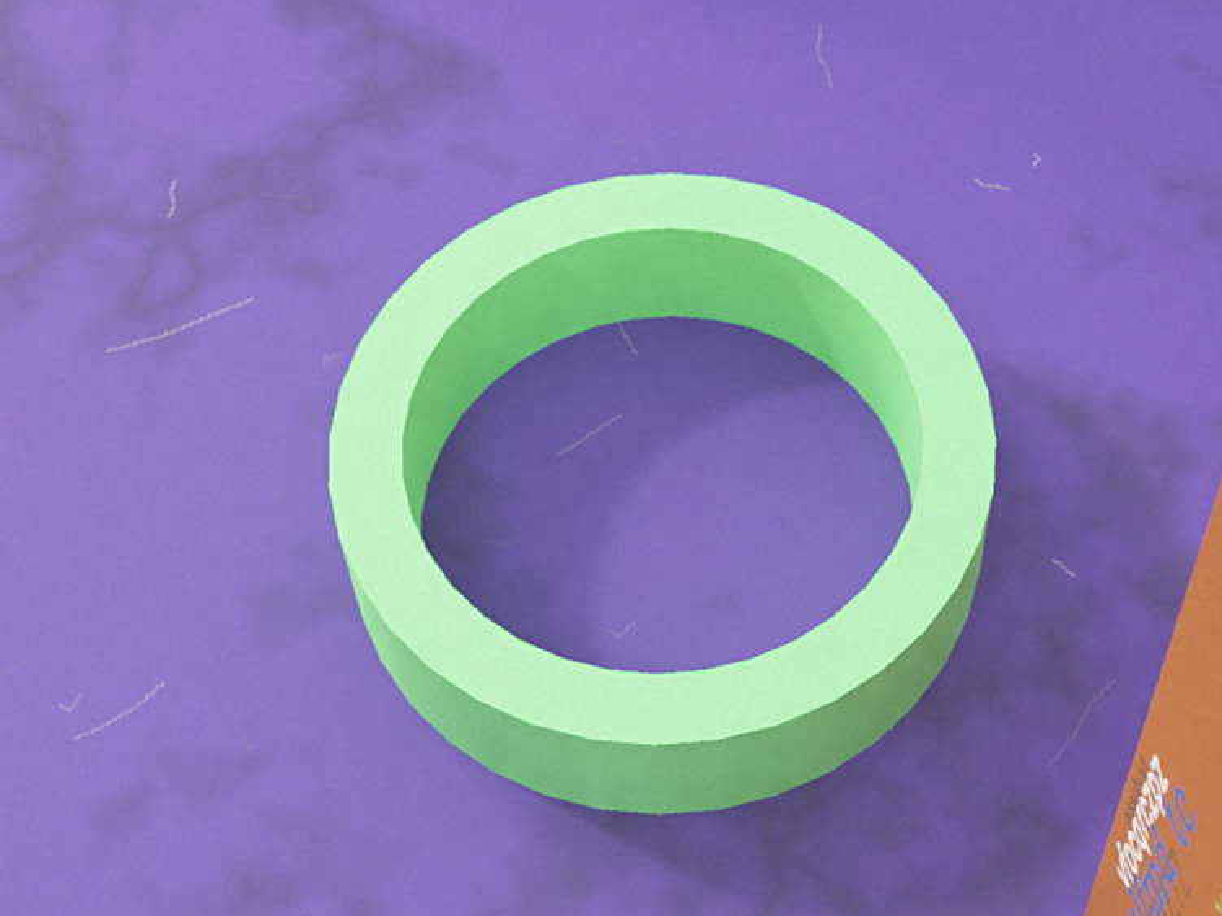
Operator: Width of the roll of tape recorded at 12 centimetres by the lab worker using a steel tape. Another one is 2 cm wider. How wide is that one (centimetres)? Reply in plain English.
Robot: That comes to 14 cm.
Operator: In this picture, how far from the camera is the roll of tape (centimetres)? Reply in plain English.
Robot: It's 49.2 cm away.
